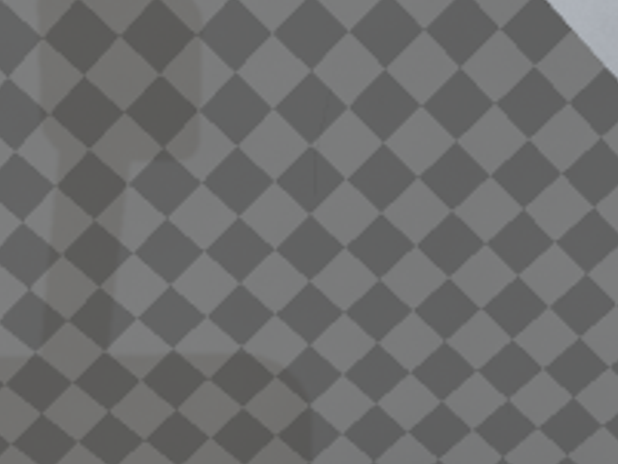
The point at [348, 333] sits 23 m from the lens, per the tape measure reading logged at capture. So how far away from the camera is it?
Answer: It looks closer to 23.1 centimeters, so I'd double-check that 23 m.
